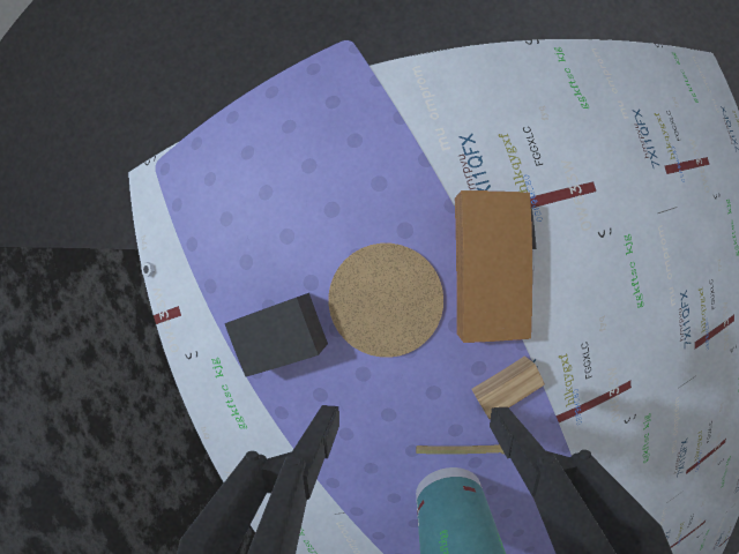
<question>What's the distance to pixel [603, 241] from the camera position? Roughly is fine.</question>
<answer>About 25 centimeters</answer>
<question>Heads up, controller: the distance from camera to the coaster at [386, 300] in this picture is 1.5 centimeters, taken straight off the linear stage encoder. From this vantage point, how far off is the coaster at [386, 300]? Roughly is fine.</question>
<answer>I think there's been a mix-up: it looks like 26 centimeters, not 1.5 centimeters.</answer>
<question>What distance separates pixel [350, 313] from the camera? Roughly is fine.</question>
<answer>About 26 centimeters</answer>
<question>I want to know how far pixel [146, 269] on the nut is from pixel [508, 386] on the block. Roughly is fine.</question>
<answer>About 35 centimeters</answer>
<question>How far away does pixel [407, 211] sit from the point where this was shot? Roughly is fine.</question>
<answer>About 26 centimeters</answer>
